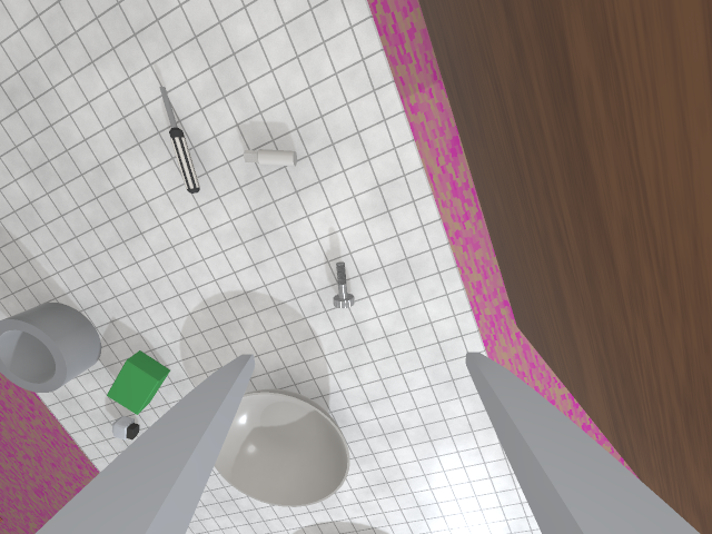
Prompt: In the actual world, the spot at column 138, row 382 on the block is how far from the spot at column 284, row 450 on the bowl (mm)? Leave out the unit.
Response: 215

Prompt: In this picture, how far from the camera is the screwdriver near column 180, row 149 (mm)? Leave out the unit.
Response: 314

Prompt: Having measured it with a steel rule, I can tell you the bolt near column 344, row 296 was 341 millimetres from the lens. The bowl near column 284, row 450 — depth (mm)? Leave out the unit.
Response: 436

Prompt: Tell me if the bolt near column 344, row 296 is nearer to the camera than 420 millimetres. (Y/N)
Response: Y

